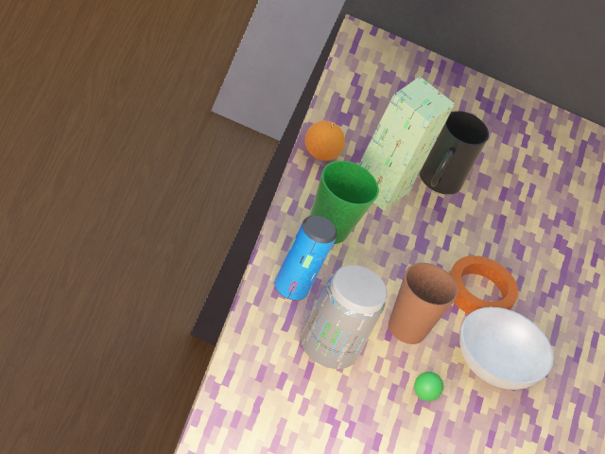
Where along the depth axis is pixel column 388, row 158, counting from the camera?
4.25 meters from the camera.
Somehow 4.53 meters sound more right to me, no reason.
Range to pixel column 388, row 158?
It's 4.25 meters away.
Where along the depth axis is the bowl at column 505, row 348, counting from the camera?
Approximately 4.18 meters.
